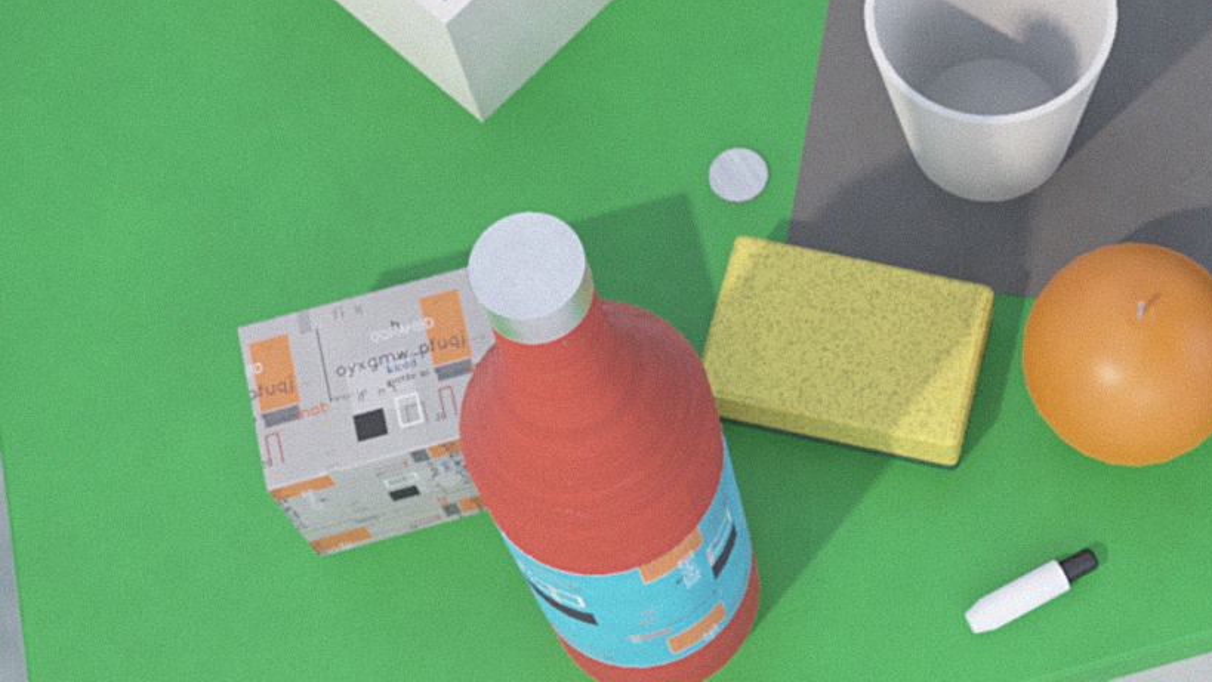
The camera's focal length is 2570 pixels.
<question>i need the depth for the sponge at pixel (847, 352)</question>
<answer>94 centimetres.</answer>
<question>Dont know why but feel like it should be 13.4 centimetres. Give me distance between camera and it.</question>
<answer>94 centimetres.</answer>
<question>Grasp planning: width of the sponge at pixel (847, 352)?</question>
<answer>6.9 centimetres.</answer>
